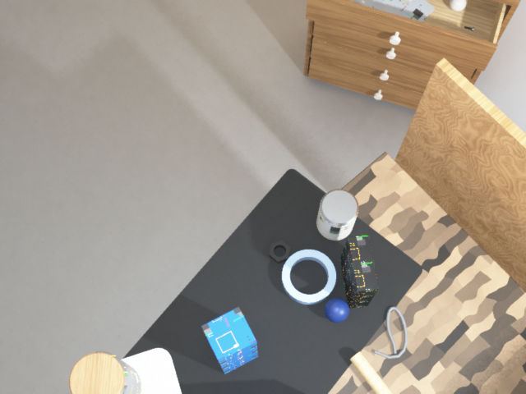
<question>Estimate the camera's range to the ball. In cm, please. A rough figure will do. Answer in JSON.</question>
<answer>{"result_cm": 144}</answer>
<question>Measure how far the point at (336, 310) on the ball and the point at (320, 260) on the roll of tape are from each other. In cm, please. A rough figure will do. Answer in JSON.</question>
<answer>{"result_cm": 11}</answer>
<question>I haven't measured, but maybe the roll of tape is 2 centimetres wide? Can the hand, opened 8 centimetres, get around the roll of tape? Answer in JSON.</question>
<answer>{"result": false}</answer>
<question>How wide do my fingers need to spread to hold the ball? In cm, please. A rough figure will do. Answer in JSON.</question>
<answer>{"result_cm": 5}</answer>
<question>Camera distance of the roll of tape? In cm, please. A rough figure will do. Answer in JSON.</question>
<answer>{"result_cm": 149}</answer>
